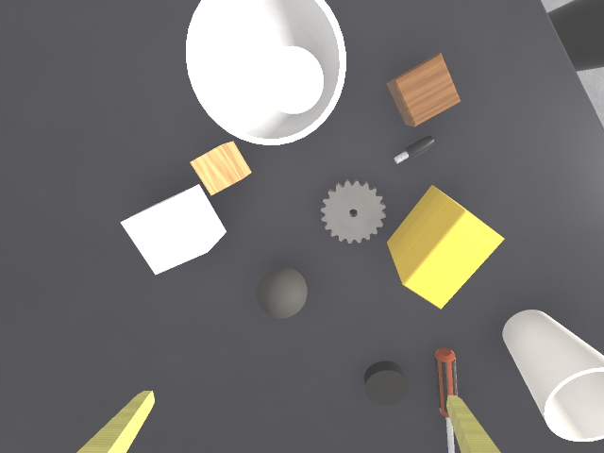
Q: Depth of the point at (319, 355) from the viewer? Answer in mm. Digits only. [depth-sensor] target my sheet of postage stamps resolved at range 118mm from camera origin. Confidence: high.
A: 334
